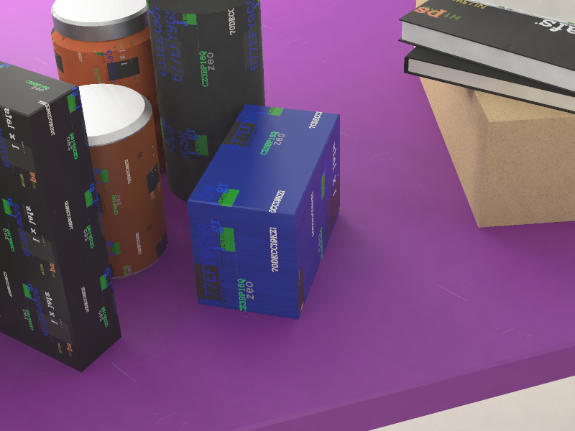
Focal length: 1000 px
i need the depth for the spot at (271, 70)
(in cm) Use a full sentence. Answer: The distance from the camera to the spot at (271, 70) is 89.2 centimetres.
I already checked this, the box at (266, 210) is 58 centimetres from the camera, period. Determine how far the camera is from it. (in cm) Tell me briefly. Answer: The depth of the box at (266, 210) is 58 centimetres.
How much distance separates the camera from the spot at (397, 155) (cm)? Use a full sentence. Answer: The distance between the lens and the spot at (397, 155) is 77.4 centimetres.
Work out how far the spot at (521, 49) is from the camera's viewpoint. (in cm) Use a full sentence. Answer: Along the camera's viewing axis, the spot at (521, 49) is 66 centimetres out.
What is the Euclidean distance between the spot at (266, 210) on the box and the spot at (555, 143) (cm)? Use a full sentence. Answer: Measured in 3D, the distance from the spot at (266, 210) on the box to the spot at (555, 143) is 20.8 centimetres.
